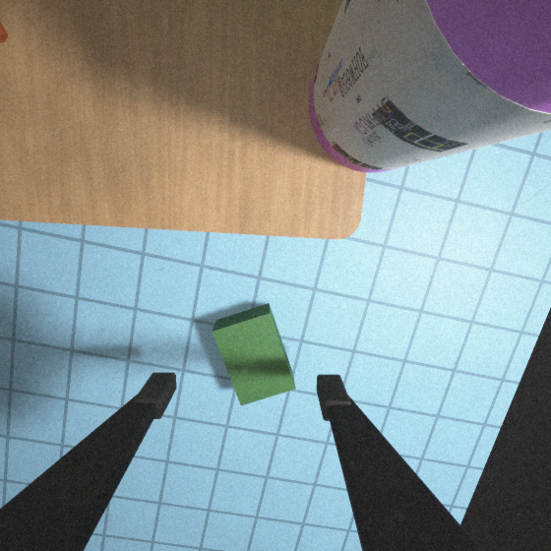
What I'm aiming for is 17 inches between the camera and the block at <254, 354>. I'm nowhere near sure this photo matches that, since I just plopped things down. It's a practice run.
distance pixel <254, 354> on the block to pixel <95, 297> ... 3.3 inches
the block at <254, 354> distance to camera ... 6 inches
